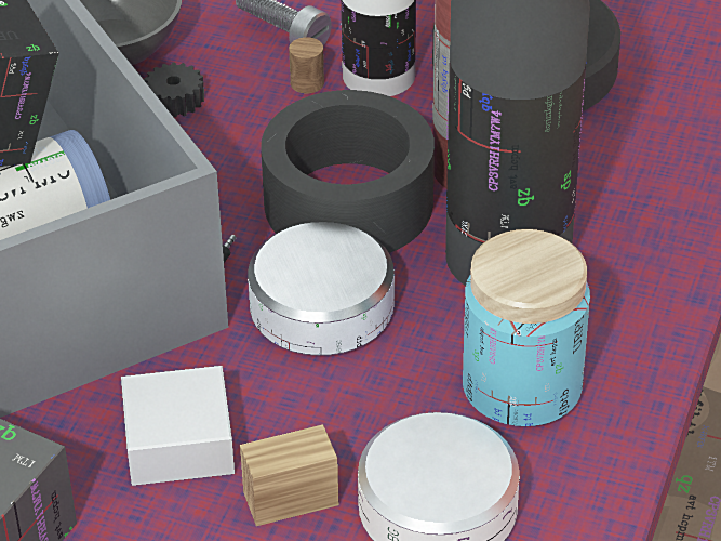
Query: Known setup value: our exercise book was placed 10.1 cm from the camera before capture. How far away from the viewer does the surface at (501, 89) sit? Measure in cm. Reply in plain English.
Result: The depth is 115.6 cm.
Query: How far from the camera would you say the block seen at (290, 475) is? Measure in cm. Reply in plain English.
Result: It's roughly 111.6 cm from the lens.
